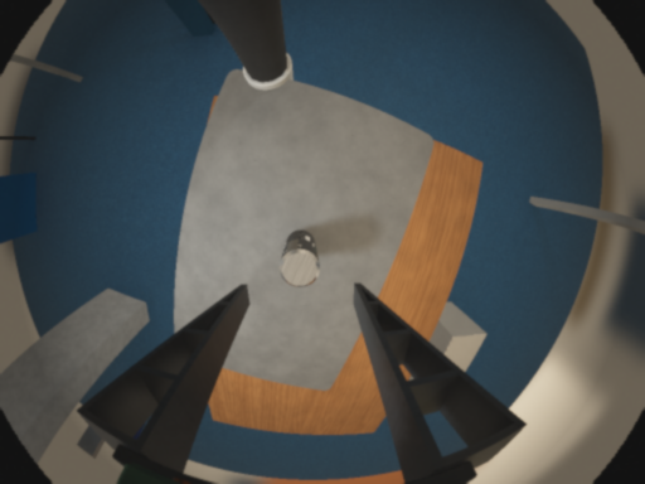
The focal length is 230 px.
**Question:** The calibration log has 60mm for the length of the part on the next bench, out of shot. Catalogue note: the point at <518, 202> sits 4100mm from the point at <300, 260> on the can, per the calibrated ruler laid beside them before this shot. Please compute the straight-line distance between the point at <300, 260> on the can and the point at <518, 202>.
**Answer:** 4100mm

